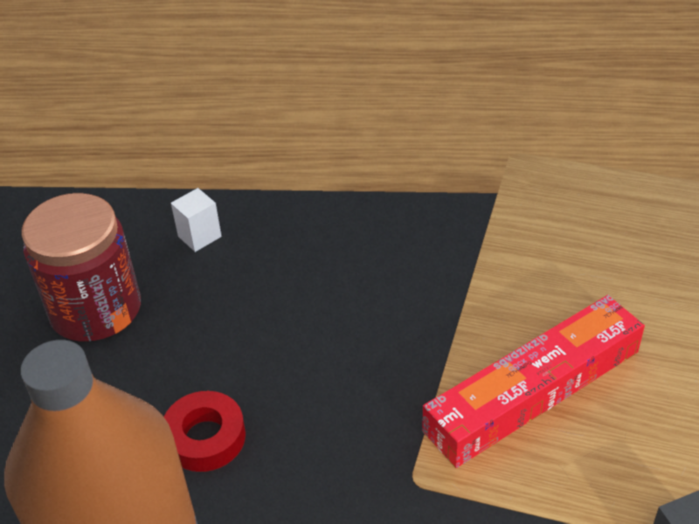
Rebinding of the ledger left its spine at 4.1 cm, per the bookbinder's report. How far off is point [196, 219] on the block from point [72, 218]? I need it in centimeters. 13.2 centimetres
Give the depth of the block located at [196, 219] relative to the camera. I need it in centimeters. 95.5 centimetres
